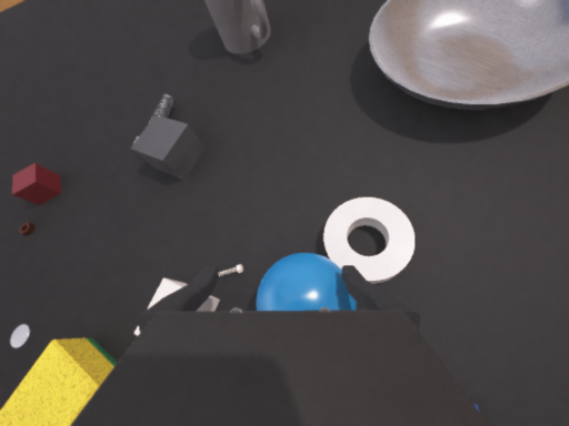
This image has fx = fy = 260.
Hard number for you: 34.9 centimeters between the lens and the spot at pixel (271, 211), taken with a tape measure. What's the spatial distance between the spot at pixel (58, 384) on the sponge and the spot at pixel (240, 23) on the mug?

54.8 centimeters.

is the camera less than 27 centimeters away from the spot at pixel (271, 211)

No.

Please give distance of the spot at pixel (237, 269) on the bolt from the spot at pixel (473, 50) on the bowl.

44.6 centimeters.

